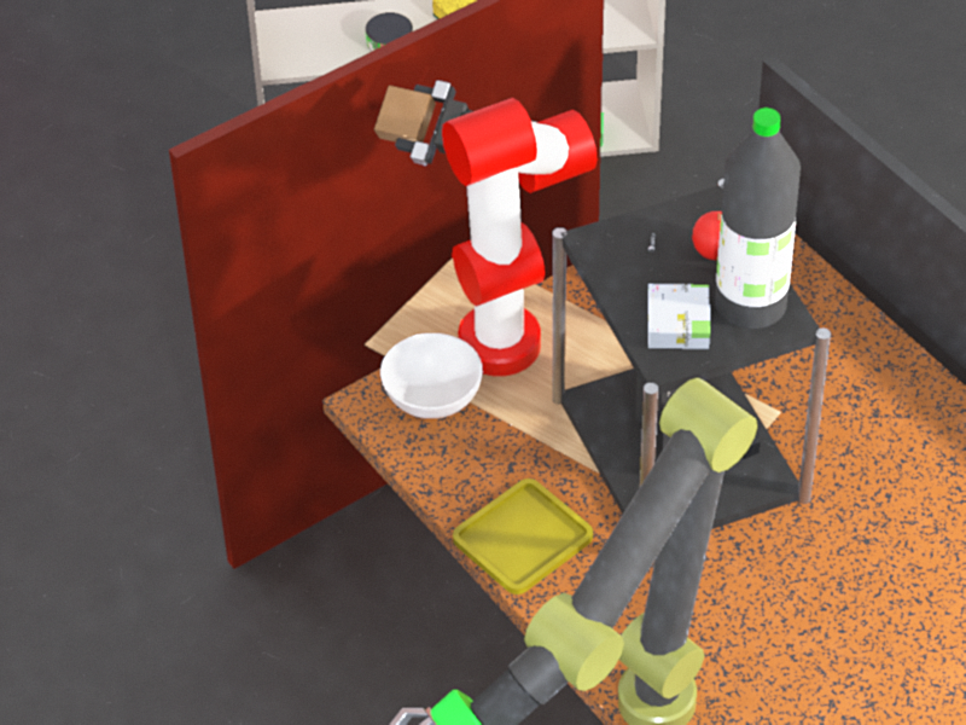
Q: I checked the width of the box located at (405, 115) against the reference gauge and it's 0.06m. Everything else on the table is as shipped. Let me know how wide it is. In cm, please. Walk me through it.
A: Real span = 6.0 cm (your figure)
No estimate is needed, so the answer is 6.0 cm.
